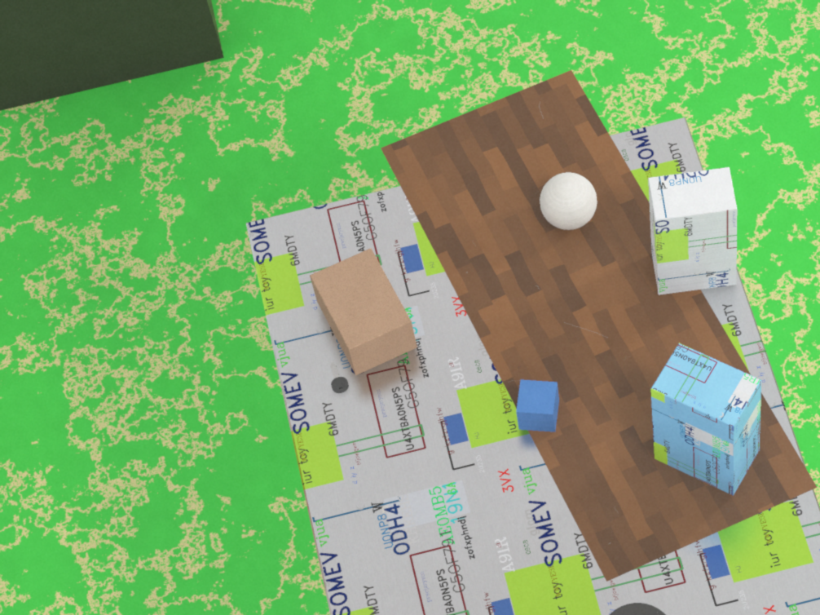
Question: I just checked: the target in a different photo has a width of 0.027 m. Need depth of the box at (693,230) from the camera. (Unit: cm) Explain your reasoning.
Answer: True size ≈ 9.5 cm
Edges: (651, 236), (736, 225)
Apparent size = √((736 - 651)² + (236 - 225)²) = 86 px
Focal length ≈ 2350 px
Distance = focal length · true size / apparent size = 2350 · 9.5 / 86 = 259.6 cm
